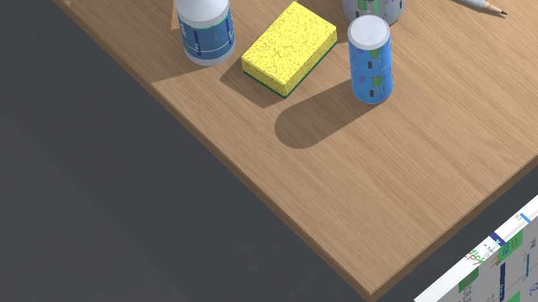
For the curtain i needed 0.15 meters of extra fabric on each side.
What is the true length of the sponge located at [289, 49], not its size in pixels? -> Roughly 0.12 meters at its longest.
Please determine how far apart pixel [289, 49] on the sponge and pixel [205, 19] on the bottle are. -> Around 0.12 meters.
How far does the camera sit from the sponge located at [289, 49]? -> The depth is 2.84 meters.
